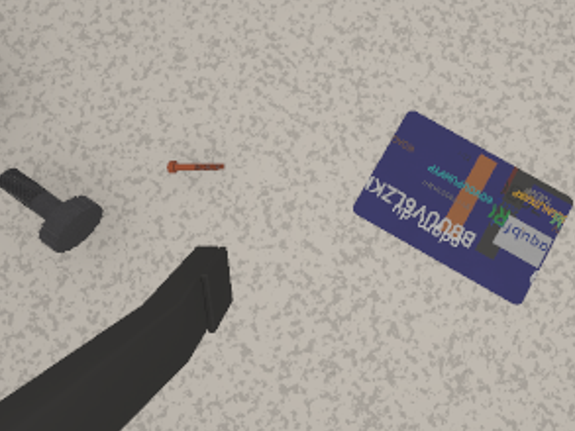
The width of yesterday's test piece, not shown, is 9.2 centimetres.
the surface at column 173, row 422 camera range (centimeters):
27.2
